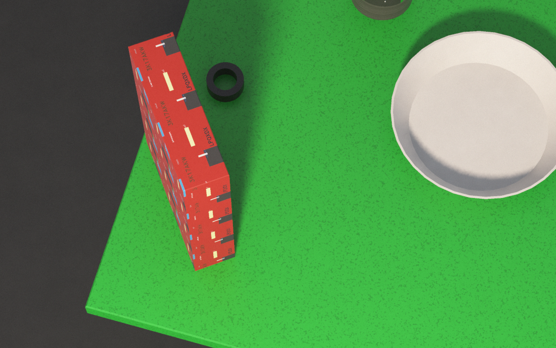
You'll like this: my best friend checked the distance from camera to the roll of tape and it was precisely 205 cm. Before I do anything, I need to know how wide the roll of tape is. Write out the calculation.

Depth ≈ 205.0 cm (your figure)
Edge pixels: (206, 82), (243, 82)
Size in the image = 243 − 206 = 37 px
Focal length ≈ 1540 px
True size = depth × size in the image ÷ focal length = 205.0 × 37 ÷ 1540 = 4.9 cm
